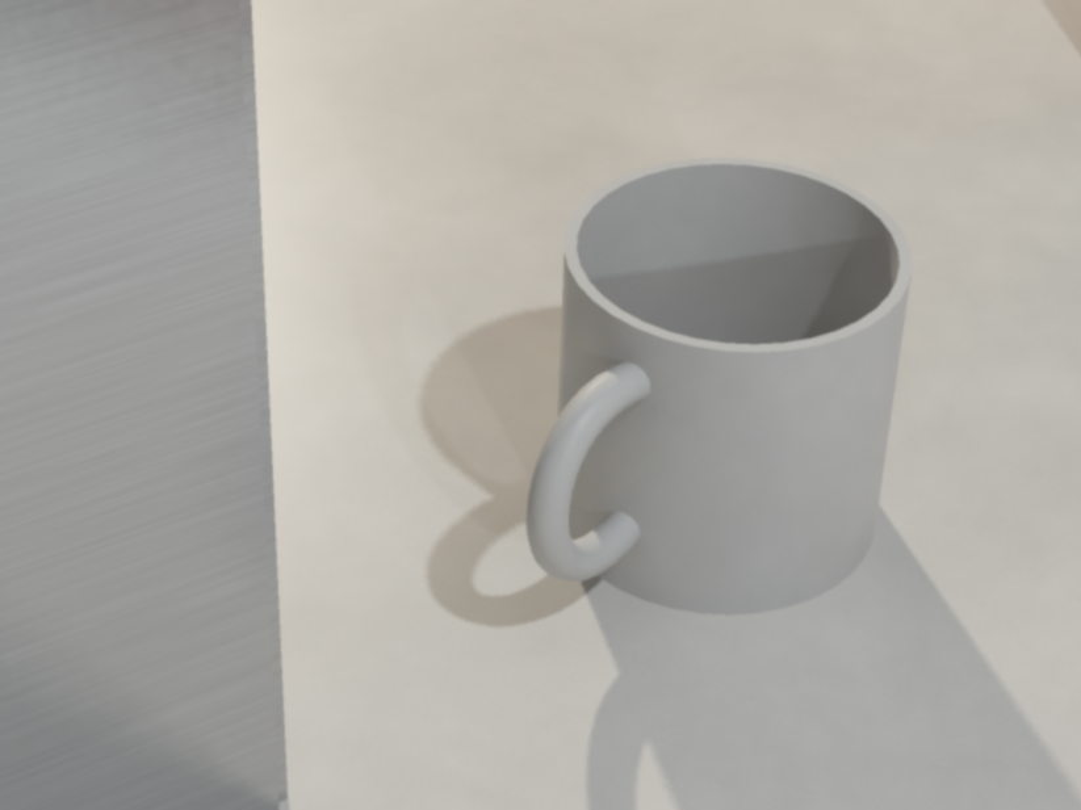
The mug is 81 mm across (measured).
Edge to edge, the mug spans 81 mm.
